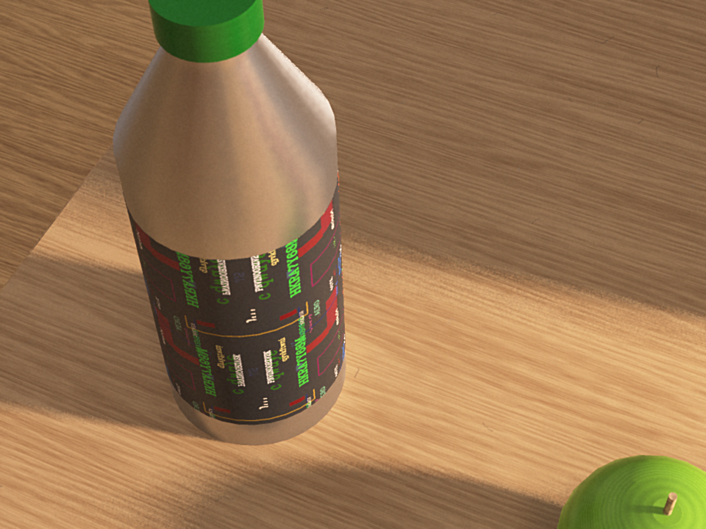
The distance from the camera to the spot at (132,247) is 531 mm.
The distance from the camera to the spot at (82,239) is 534 mm.
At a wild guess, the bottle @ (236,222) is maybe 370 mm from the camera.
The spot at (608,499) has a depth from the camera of 402 mm.
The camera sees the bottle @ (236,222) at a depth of 373 mm.
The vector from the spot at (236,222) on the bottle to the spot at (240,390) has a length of 90 mm.
